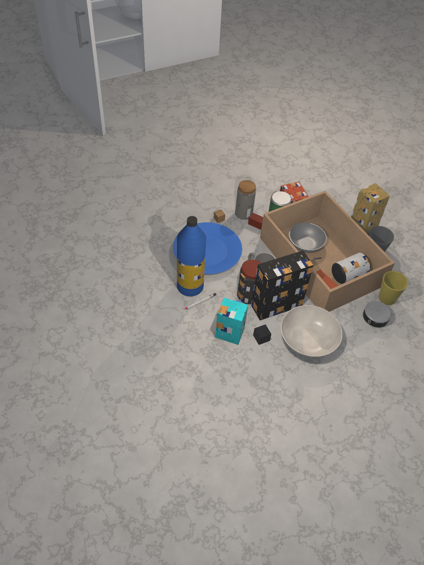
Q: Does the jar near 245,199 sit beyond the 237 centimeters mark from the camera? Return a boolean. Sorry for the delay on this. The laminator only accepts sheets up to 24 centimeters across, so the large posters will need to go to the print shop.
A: False.
